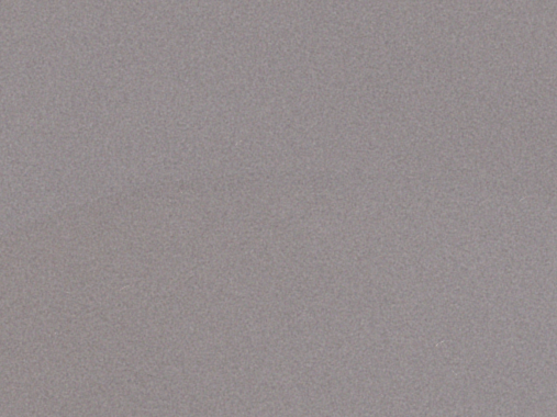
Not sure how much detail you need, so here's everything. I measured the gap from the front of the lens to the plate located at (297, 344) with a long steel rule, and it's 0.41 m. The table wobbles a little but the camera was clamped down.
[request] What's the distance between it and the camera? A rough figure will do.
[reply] 0.41 m
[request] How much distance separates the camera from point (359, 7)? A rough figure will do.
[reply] approximately 0.51 m
